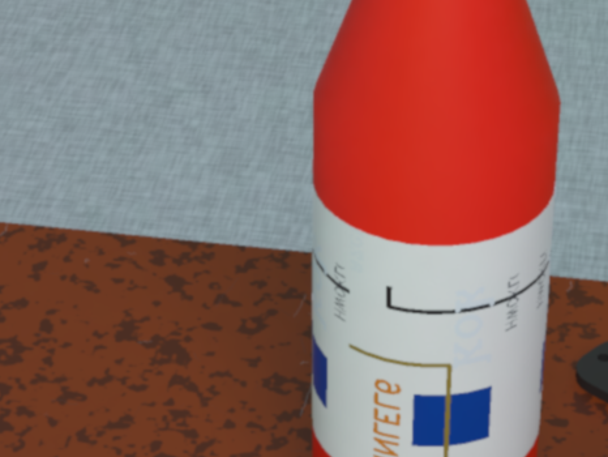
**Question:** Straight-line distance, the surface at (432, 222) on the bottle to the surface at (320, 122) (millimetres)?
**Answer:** 37

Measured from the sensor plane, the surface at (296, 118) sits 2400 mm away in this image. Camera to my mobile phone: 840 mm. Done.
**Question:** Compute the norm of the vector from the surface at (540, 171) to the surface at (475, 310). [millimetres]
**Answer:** 38

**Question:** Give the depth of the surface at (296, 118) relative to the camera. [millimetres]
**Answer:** 2400

